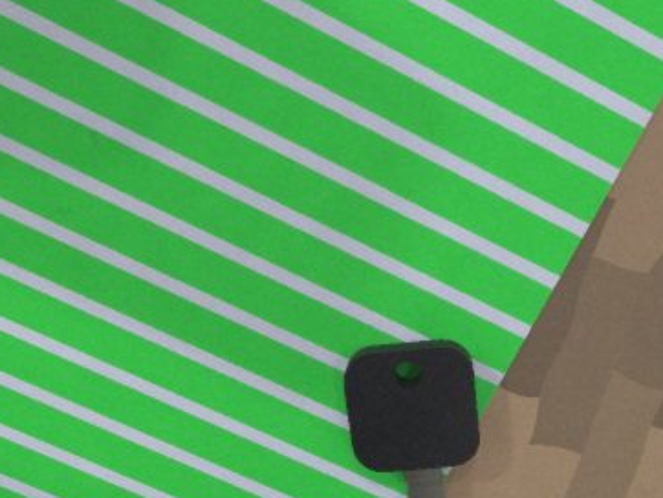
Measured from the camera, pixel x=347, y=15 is 10.2 centimeters away.
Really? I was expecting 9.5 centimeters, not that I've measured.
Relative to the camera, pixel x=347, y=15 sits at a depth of 10.2 centimeters.
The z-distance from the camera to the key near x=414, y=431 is 10.8 centimeters.
